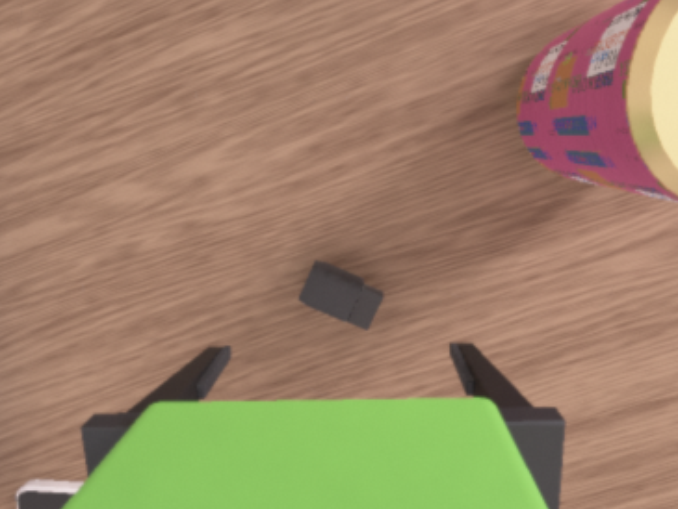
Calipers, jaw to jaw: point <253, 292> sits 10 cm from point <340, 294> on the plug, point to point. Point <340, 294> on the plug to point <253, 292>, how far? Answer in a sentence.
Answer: Measured in 3D, the distance from point <340, 294> on the plug to point <253, 292> is 10 cm.
